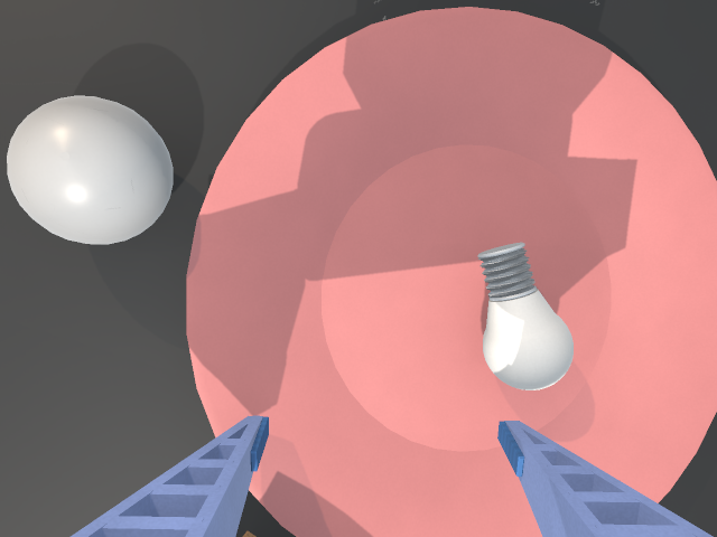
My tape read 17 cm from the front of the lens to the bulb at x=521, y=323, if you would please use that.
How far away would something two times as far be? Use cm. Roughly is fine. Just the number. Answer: 34
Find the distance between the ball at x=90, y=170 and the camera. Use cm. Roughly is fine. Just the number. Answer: 13
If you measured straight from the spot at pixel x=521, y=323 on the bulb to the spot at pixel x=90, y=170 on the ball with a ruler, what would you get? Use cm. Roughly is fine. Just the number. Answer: 15
